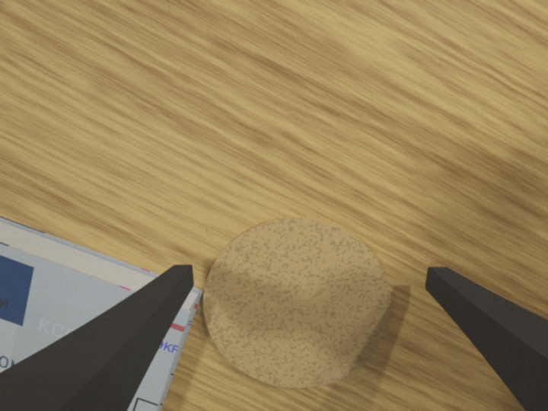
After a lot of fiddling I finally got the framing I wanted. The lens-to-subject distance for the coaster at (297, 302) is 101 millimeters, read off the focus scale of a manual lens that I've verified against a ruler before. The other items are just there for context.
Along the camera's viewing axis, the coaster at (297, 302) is 101 millimeters out.
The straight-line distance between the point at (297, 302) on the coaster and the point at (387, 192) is 52 millimeters.
